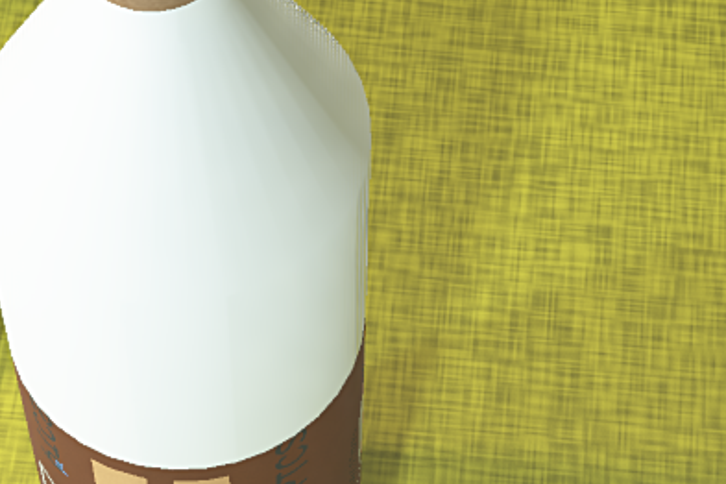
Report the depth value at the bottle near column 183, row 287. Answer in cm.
About 51.2 cm from the camera.
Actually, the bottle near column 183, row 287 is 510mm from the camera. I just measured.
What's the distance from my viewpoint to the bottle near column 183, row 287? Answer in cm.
That's 51 cm.
